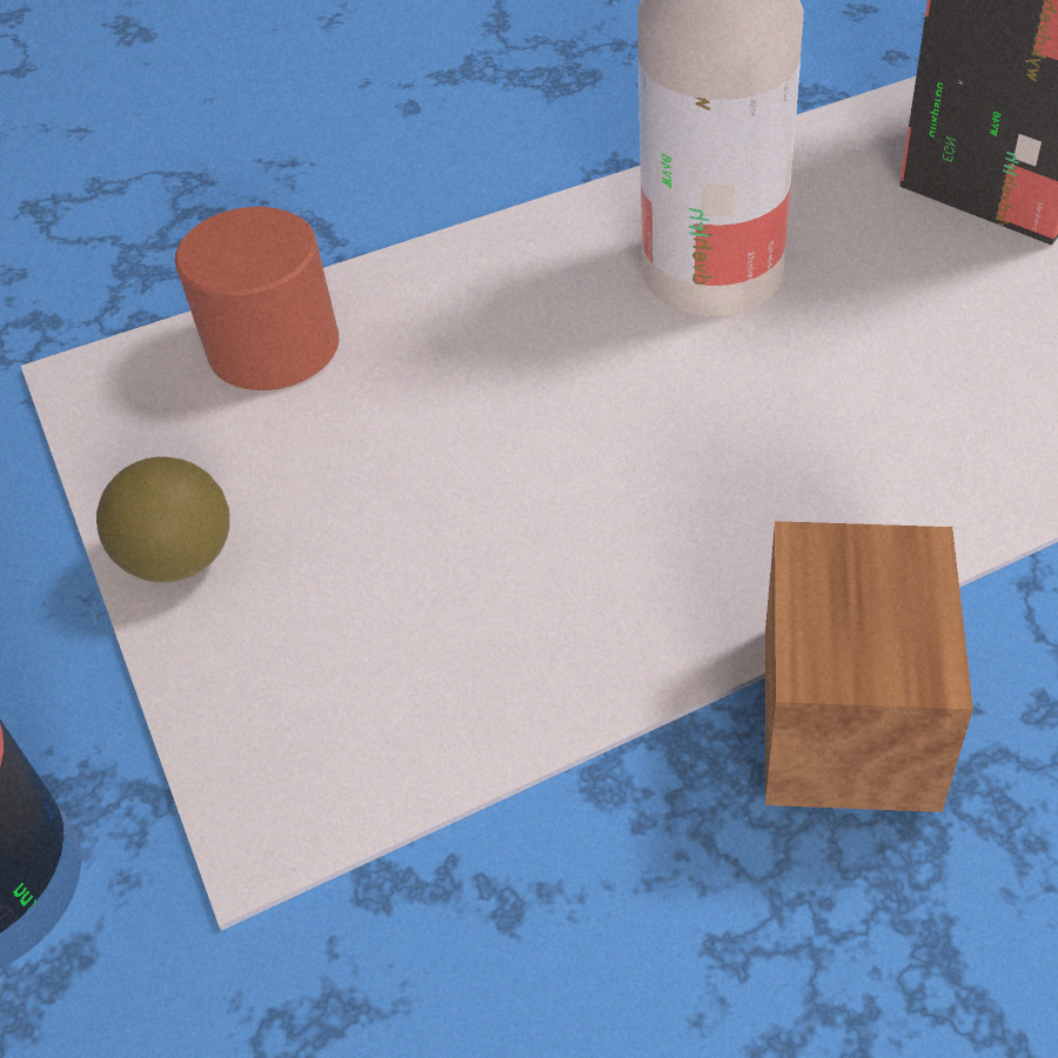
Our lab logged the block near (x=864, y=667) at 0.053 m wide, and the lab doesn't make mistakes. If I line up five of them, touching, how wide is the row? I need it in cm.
Going by the figure you gave, it's 26.5 cm.

